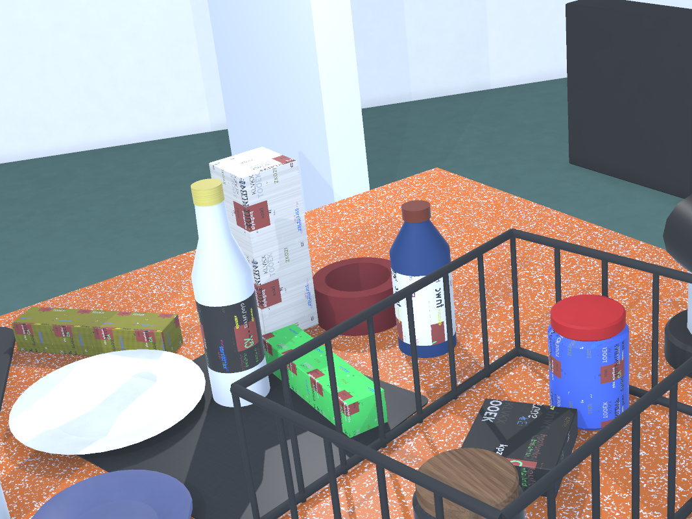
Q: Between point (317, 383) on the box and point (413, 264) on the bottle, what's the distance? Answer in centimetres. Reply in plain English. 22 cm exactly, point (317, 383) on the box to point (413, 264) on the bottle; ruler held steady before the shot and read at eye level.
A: Based on your figure, 22 cm.
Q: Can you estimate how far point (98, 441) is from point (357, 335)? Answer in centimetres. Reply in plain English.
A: I get 43.2 cm.
